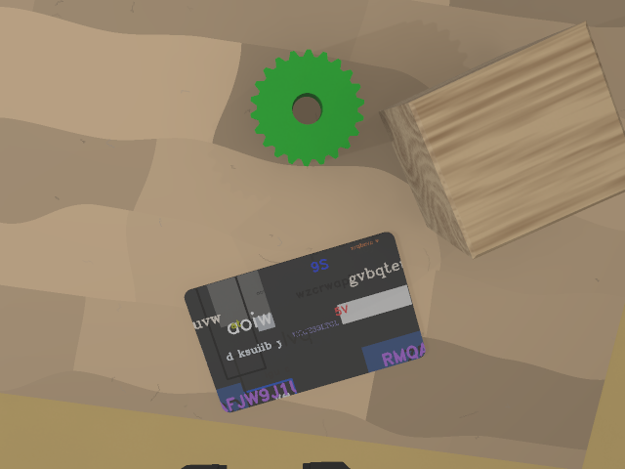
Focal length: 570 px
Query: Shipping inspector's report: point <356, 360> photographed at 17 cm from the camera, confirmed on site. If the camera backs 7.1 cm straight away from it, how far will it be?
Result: That would be 24.1 cm.
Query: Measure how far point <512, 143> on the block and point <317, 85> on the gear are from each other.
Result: 5.2 cm
